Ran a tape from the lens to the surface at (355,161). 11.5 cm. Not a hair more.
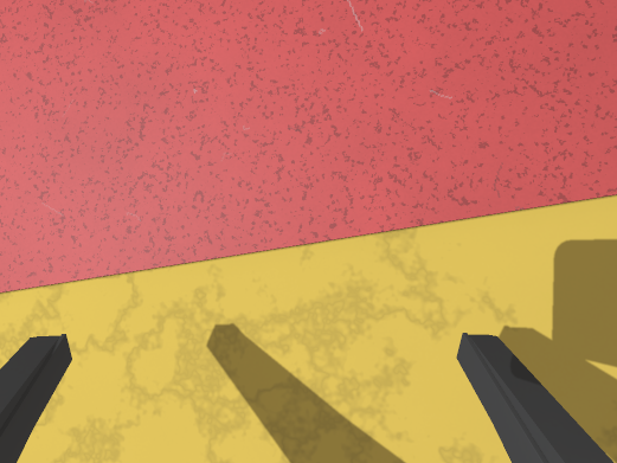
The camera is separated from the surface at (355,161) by 11.5 cm.
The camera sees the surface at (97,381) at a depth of 11.9 cm.
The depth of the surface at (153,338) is 11.9 cm.
